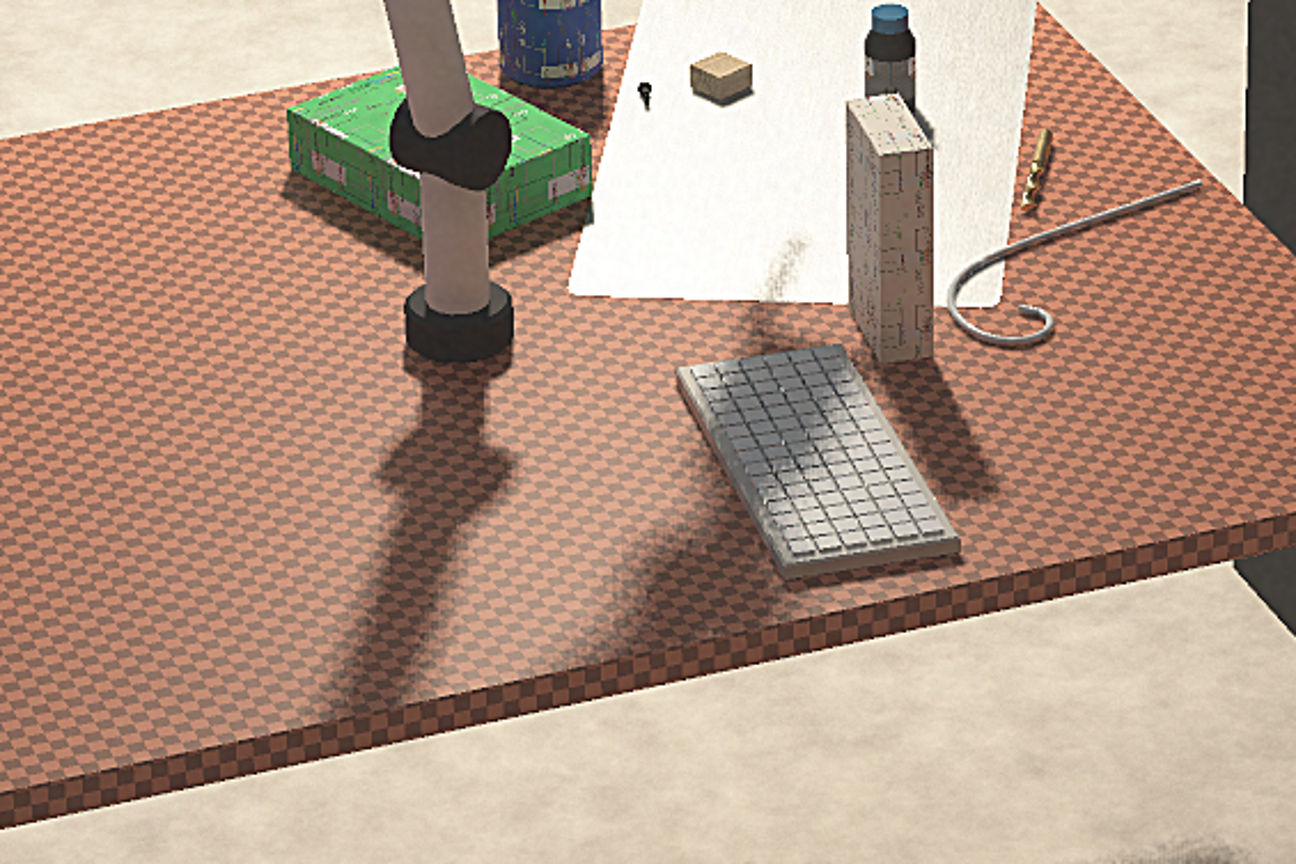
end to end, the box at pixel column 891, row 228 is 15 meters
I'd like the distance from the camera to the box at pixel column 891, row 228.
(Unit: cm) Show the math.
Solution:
15 meters can't be right, so I'll go by the picture.
Real size ≈ 20.0 cm
Endpoints: (889, 95), (889, 360)
Size in pixels = 360 - 95 = 265 px
Focal length ≈ 5740 px
Distance from the camera = focal length * real size / size in pixels = 5740 * 20.0 / 265 = 433.2 cm
